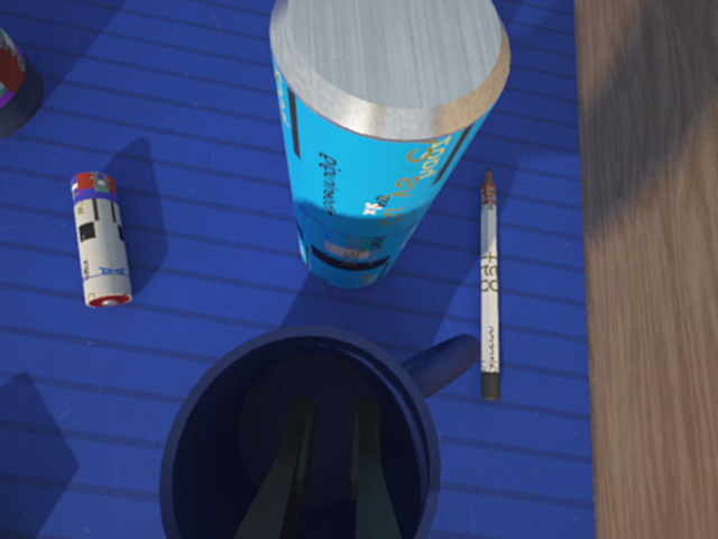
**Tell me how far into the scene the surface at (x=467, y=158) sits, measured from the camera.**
9 inches.

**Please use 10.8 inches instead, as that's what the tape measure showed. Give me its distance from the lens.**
10.8 inches.

